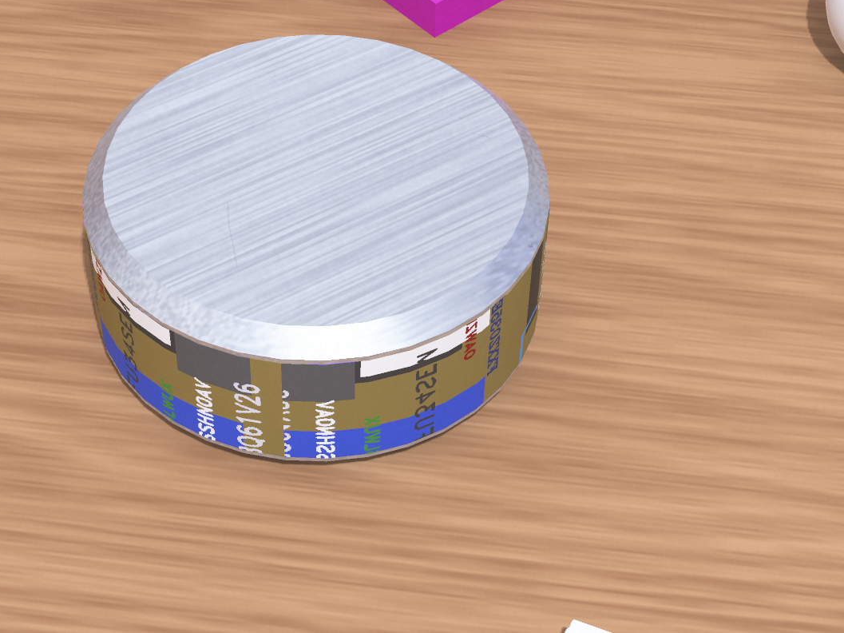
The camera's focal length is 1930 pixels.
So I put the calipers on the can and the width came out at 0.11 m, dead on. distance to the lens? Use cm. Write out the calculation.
Real span ~ 11.0 cm (your figure)
Opposite edges: (87, 247), (545, 247)
Span in pixels = 545 - 87 = 458 px
Distance = focal length * real span / span in pixels = 1930 * 11.0 / 458 = 46.4 cm
